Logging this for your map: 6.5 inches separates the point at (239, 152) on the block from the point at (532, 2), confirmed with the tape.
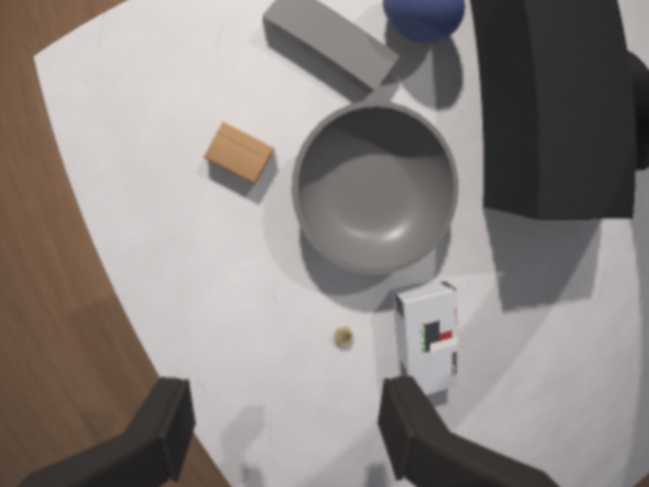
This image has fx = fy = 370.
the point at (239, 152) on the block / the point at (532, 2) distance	6.5 inches.
